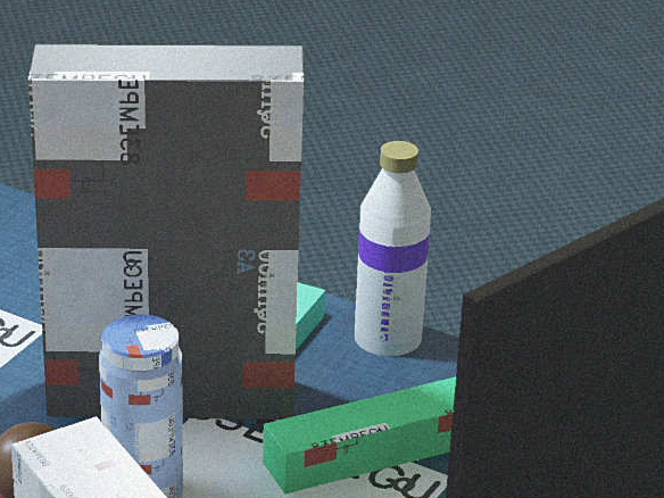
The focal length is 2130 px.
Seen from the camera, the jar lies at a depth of 5.1 feet.
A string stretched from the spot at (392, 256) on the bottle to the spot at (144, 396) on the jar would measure 1 foot.
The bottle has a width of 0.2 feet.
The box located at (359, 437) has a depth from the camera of 5.9 feet.
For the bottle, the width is 0.2 feet.
